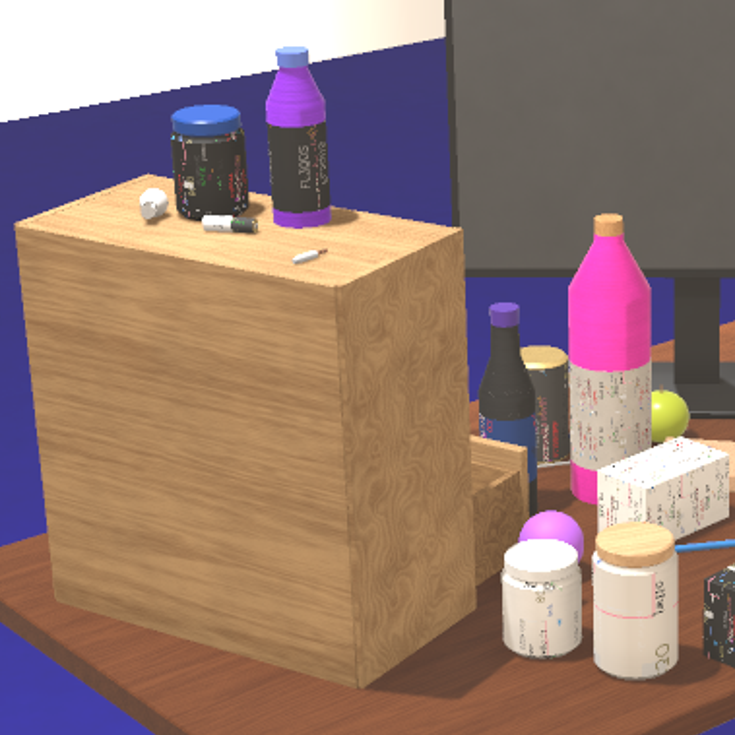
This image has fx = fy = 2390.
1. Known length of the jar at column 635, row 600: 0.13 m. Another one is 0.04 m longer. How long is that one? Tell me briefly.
It works out to 0.17 m.
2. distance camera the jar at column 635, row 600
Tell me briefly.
Measured from the camera, the jar at column 635, row 600 is 1.95 m away.
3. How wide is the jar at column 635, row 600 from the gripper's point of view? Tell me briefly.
The jar at column 635, row 600 has a width of 0.07 m.
